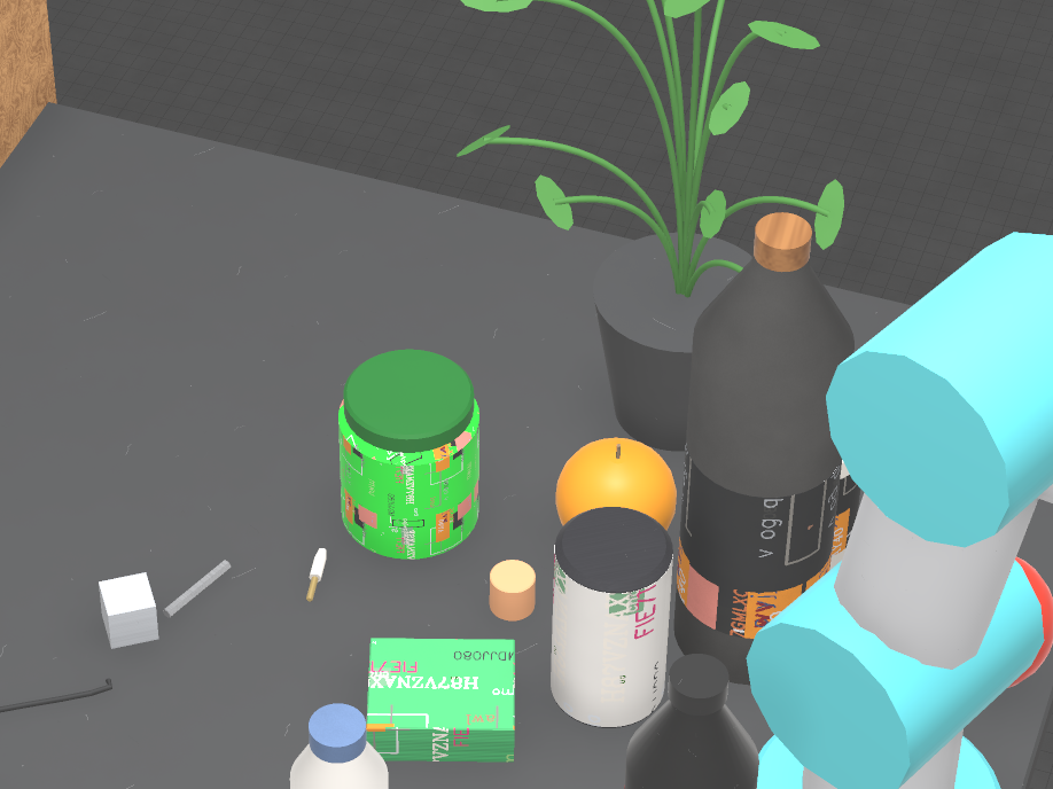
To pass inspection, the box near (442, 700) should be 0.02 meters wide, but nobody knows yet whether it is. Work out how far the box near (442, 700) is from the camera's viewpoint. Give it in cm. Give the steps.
True span ≈ 8.3 cm
Endpoints: (367, 699), (514, 700)
Apparent span = √((514 - 367)² + (700 - 699)²) = 147 px
Focal length ≈ 3330 px
Distance from the camera = focal length · true span / apparent span = 3330 · 8.3 / 147 = 188.0 cm
